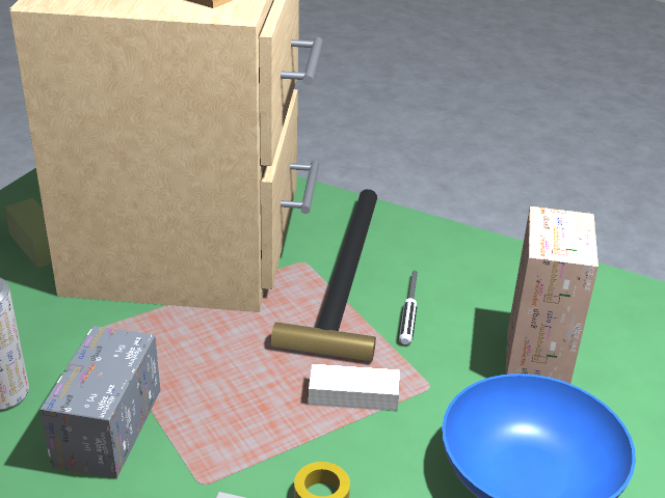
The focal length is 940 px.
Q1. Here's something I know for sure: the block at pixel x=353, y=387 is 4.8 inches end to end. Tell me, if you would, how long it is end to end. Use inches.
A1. 4.8 inches.

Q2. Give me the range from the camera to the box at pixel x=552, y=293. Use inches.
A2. 48.7 inches.

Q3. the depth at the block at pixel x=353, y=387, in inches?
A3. 50.6 inches.

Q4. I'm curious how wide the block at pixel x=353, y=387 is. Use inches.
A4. 2.2 inches.

